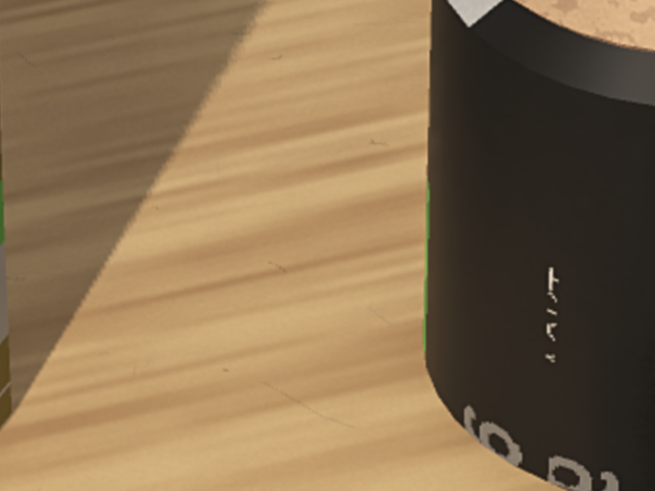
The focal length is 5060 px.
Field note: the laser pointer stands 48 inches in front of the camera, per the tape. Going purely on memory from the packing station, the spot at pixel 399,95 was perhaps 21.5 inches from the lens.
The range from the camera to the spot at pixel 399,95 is 31.7 inches.
